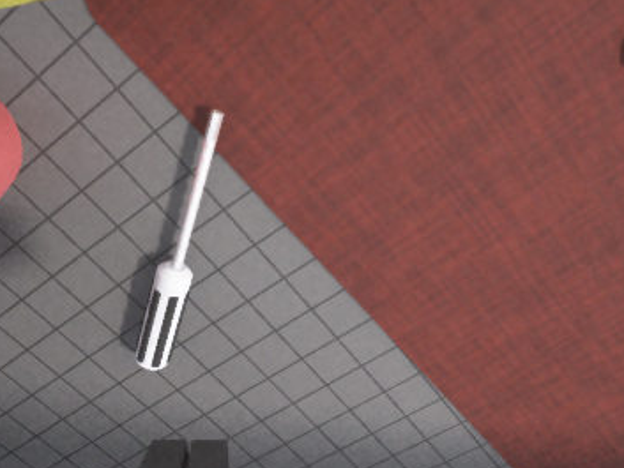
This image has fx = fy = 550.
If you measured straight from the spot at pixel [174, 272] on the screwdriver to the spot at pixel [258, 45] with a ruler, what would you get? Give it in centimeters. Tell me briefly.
9.1cm or so.

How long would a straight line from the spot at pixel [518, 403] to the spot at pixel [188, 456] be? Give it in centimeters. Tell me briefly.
It comes to 20cm.

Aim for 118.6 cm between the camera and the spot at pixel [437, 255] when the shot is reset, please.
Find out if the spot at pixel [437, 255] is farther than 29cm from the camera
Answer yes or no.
No.

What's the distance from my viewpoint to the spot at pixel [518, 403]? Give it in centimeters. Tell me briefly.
It's roughly 26.5cm from the lens.

